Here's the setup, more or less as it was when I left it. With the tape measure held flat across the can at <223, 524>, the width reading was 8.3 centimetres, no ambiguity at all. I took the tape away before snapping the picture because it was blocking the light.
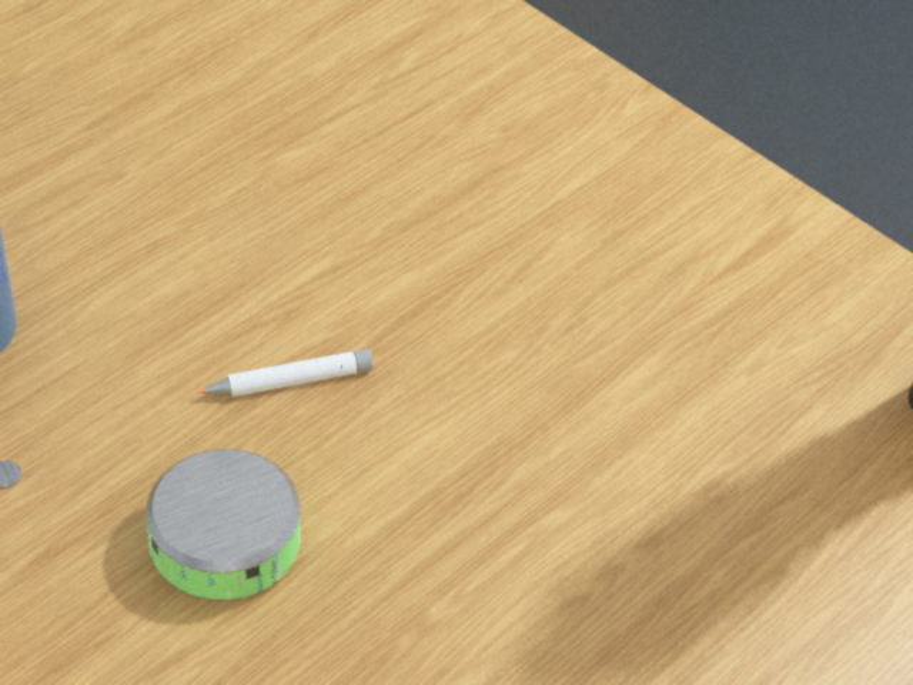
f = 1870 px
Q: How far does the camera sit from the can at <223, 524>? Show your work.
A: Real size ≈ 8.3 cm, as given
Edges: (147, 524), (300, 524)
Size in pixels = 300 − 147 = 153 px
Distance = focal length × real size / size in pixels = 1870 × 8.3 / 153 = 101.4 cm
